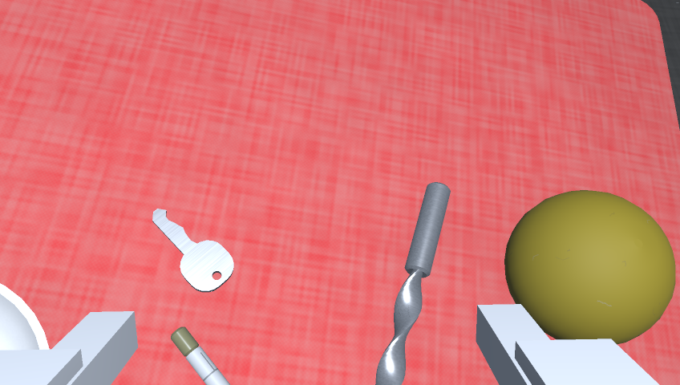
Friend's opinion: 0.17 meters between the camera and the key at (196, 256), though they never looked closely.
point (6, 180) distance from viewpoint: 0.23 meters
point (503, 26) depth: 0.33 meters
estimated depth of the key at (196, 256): 0.23 meters
